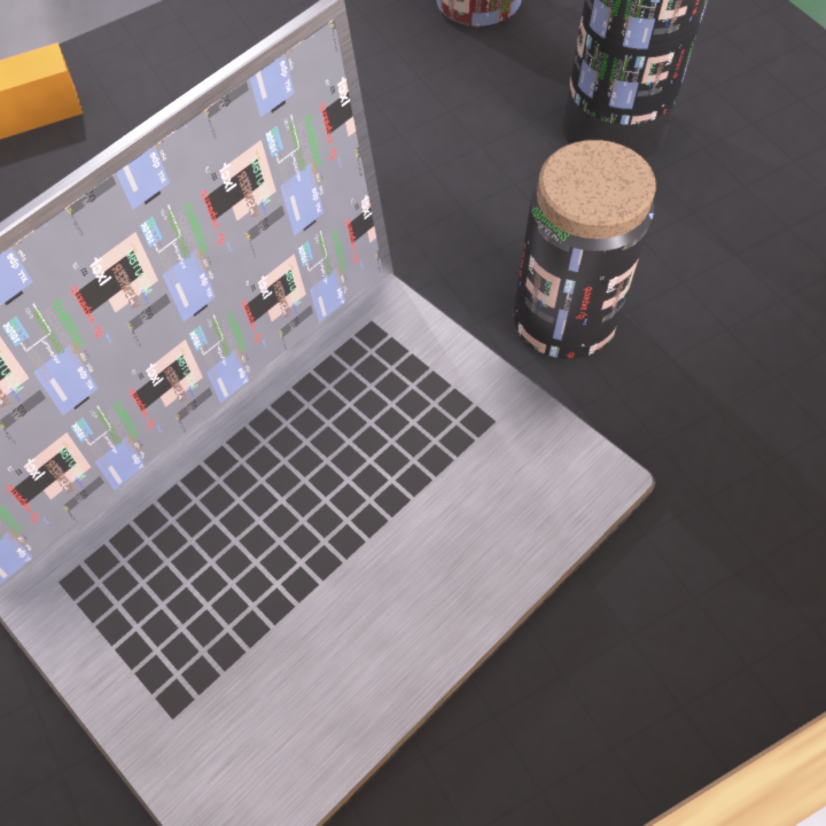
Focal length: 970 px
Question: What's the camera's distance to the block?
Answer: 761 millimeters

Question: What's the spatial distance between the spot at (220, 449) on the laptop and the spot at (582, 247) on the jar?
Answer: 249 millimeters

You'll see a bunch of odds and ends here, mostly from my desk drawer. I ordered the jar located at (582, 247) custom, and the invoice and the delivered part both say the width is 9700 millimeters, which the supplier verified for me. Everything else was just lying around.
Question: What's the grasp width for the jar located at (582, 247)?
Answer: I think there's been a mix-up: it looks like 66 millimeters, not 9700 millimeters.

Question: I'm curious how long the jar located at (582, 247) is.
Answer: 141 millimeters

